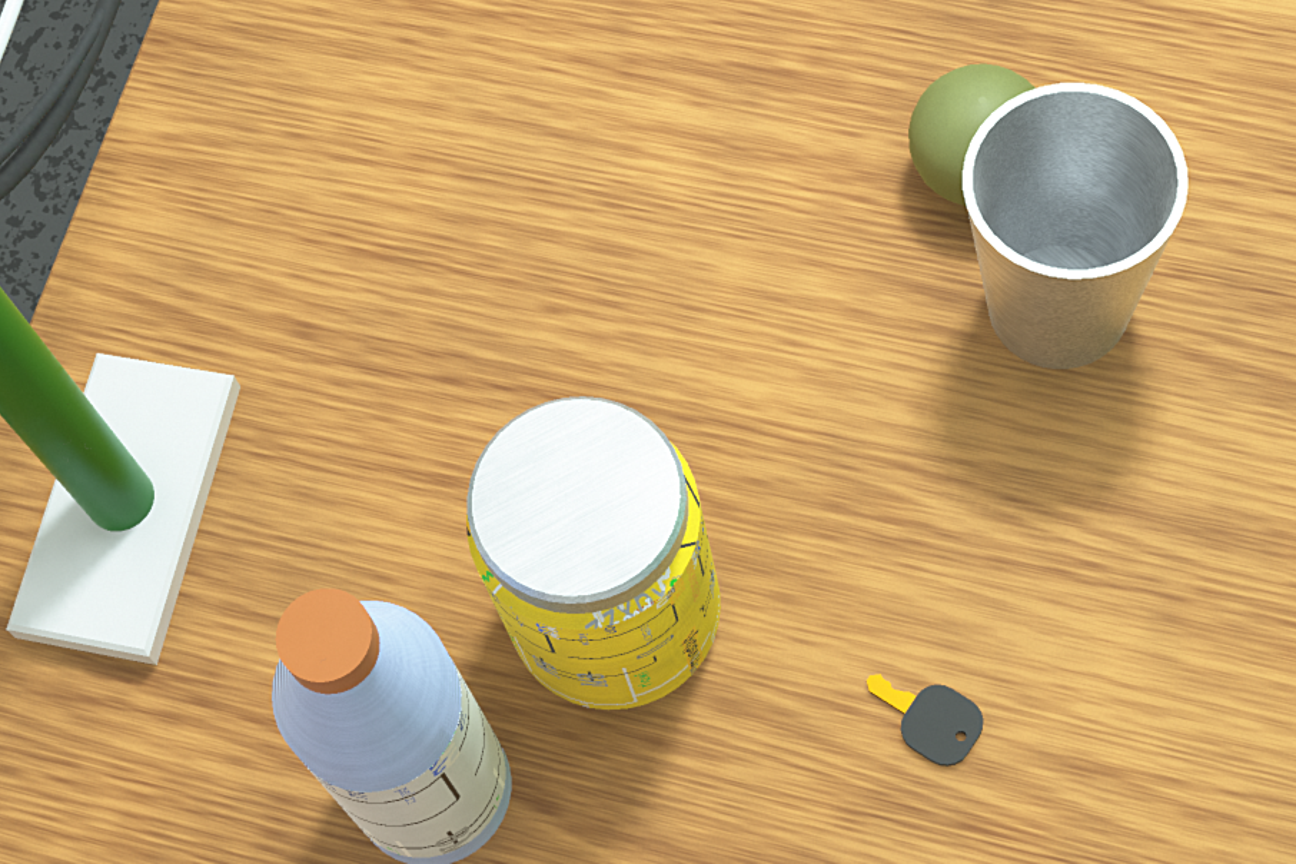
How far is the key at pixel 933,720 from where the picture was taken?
90.4 centimetres
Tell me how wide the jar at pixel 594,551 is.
7.9 centimetres
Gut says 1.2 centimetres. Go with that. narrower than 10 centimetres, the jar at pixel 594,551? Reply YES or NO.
YES
